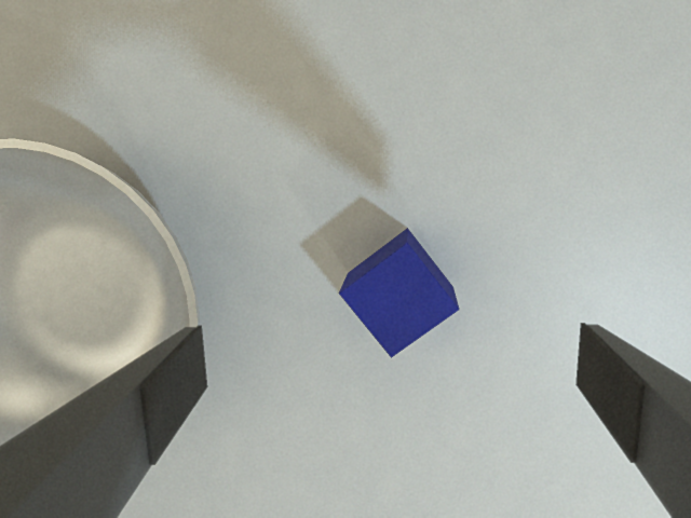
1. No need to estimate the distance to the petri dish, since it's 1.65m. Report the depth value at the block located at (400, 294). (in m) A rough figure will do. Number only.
0.2
